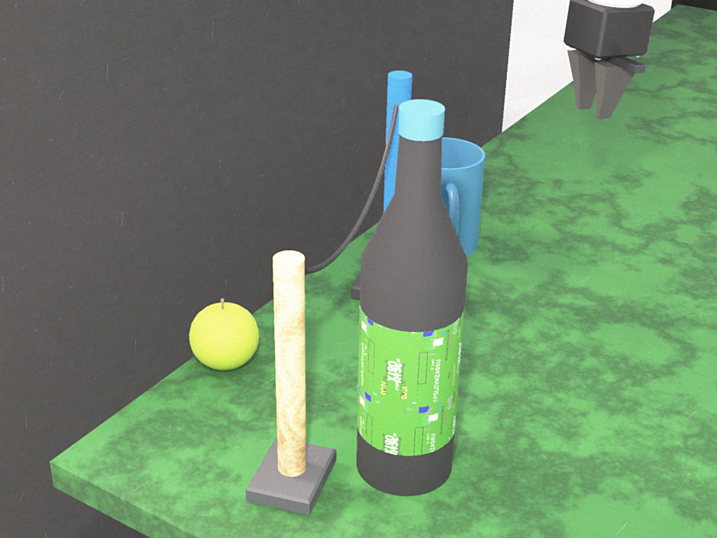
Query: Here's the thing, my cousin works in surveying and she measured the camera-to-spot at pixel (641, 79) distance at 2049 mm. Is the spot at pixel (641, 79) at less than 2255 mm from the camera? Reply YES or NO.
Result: YES
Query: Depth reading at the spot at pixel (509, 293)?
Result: 1370 mm
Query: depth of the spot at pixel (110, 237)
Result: 1692 mm
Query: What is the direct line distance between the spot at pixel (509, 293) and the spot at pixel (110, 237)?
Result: 663 mm
